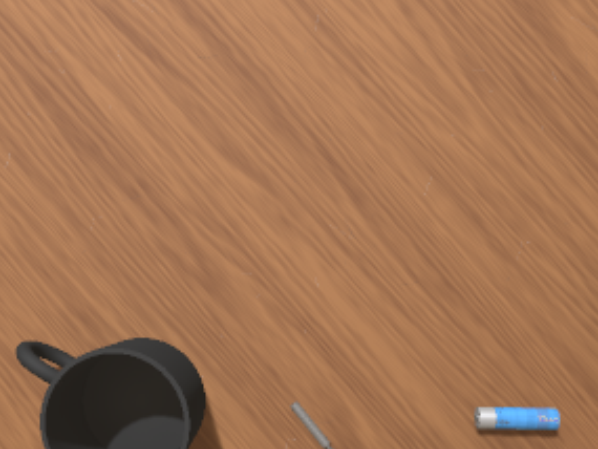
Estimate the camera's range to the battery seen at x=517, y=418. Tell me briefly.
Estimated at 18.1 inches.

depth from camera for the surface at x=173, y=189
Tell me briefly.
The camera is 19 inches from the surface at x=173, y=189.

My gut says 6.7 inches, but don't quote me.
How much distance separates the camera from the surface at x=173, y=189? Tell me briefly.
I'd say 19 inches.

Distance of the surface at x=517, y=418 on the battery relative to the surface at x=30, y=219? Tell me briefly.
About 13.8 inches, straight-line.

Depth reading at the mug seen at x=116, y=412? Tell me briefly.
I'd estimate 18.3 inches.

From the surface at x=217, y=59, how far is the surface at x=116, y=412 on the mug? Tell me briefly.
9.7 inches

